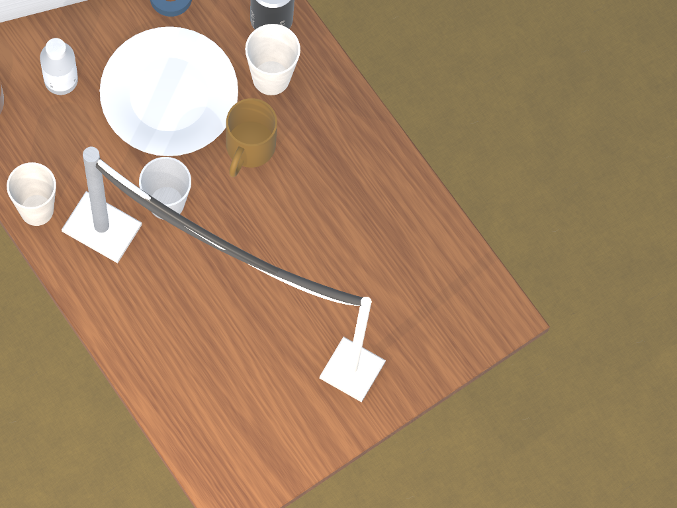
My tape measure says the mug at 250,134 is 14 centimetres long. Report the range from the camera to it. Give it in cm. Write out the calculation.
True span ≈ 14.0 cm (as stated)
Edge pixels: (251, 98), (251, 167)
Apparent span = 167 - 98 = 69 px
Focal length ≈ 2450 px
Depth = focal length · true span / apparent span = 2450 · 14.0 / 69 = 497.1 cm
